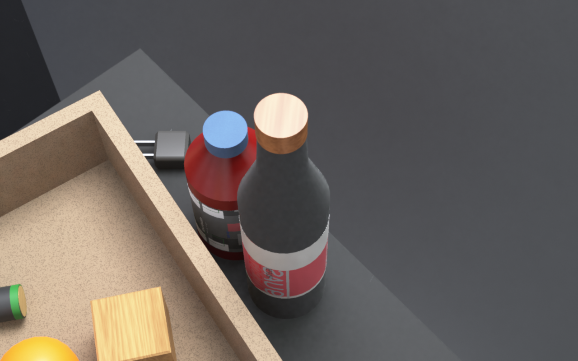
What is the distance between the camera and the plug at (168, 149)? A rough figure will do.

76 centimeters

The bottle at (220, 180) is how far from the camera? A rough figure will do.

64 centimeters

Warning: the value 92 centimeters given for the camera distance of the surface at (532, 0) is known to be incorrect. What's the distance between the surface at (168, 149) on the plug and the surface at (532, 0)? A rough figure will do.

126 centimeters

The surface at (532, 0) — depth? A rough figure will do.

183 centimeters

